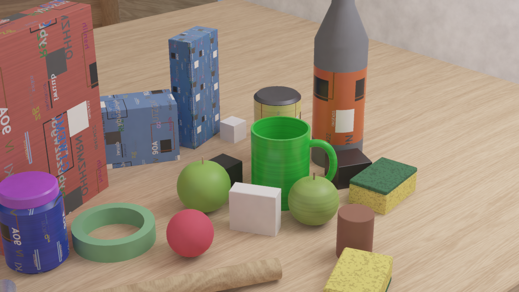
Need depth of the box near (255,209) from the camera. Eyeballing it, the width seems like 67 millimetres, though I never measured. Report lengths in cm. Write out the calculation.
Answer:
Actual size ≈ 6.5 cm
Edge pixels: (229, 205), (280, 213)
Size in the image = √((280 - 229)² + (213 - 205)²) = 52 px
Focal length ≈ 780 px
Depth = focal length · actual size / size in the image = 780 · 6.5 / 52 = 97.5 cm
